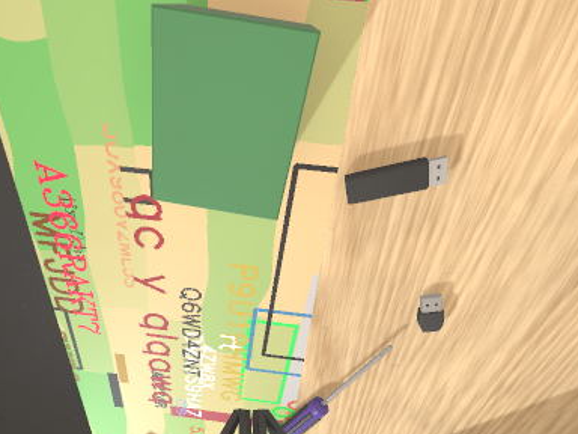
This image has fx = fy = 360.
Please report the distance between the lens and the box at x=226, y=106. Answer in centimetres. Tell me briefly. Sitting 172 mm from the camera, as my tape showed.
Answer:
That's 17.2 cm.
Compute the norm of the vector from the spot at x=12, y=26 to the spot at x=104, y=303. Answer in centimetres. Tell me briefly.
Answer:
22.1 cm
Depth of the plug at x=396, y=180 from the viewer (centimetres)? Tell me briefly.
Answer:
Depth: 25.5 cm.
